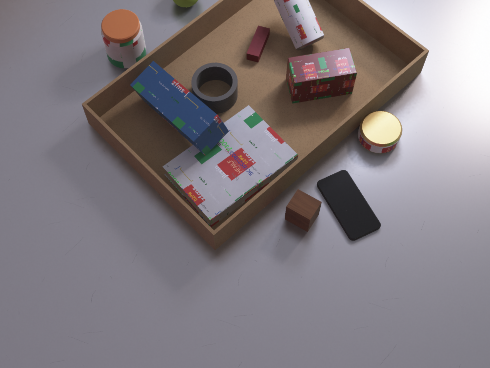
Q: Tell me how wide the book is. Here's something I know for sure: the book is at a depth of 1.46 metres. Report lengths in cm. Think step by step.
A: Distance ≈ 146.0 cm, as given
Edges: (216, 144), (253, 195)
Span in pixels = sqrt((253 - 216)^2 + (195 - 144)^2) = 63 px
Focal length ≈ 730 px
True span = distance * span in pixels / focal length = 146.0 * 63 / 730 = 12.6 cm
